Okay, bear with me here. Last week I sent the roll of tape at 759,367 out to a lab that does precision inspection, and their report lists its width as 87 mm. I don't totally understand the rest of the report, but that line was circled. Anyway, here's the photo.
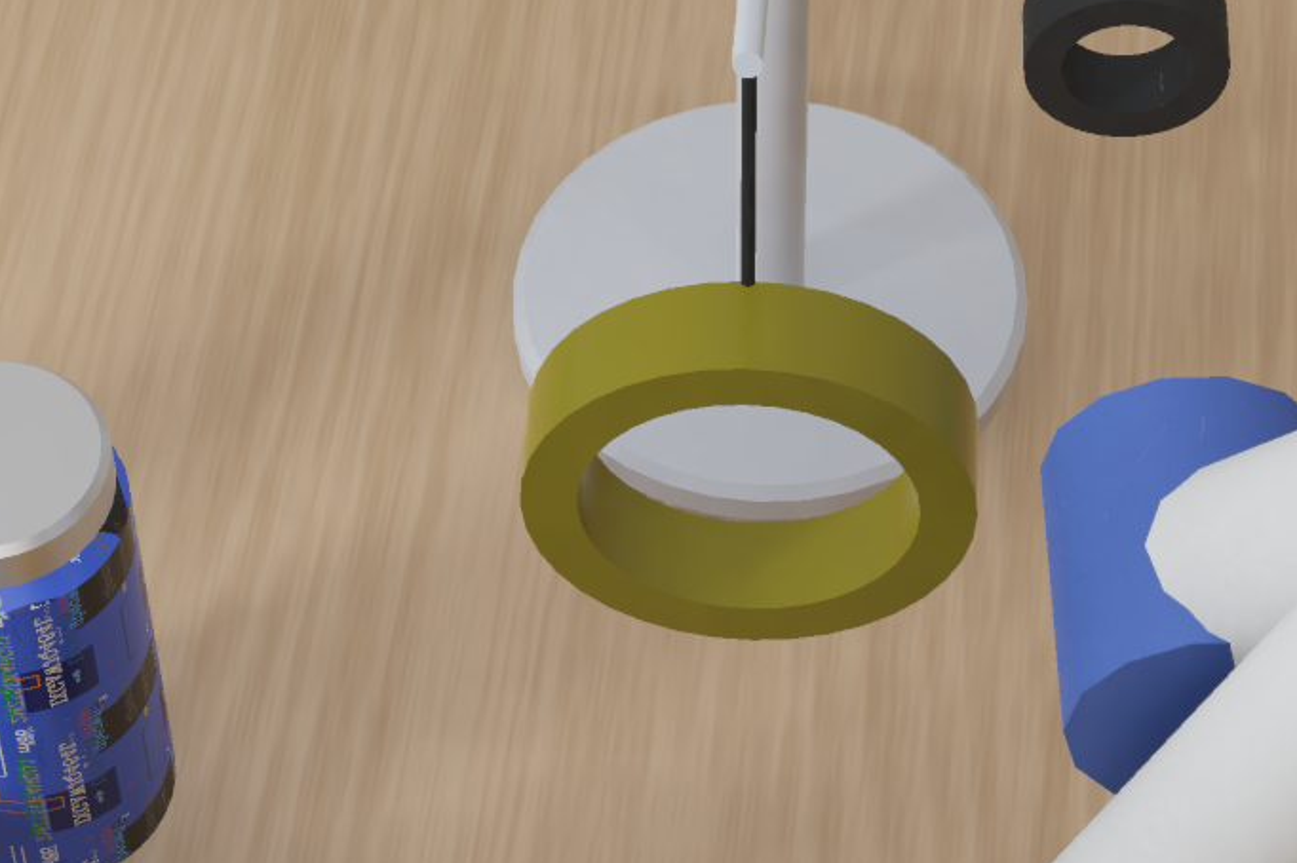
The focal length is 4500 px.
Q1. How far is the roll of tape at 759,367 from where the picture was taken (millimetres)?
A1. Approximately 843 mm

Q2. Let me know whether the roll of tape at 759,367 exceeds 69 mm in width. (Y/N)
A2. Y

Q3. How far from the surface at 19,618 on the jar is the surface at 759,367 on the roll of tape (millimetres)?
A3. Approximately 158 mm

